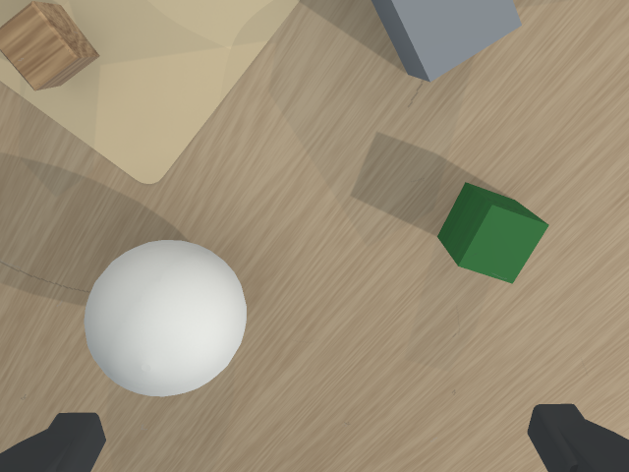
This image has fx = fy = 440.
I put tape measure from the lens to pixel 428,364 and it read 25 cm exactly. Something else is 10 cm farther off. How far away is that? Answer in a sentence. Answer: It works out to 35 cm.
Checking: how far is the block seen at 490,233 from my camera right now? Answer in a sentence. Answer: The block seen at 490,233 has a depth from the camera of 18.3 cm.
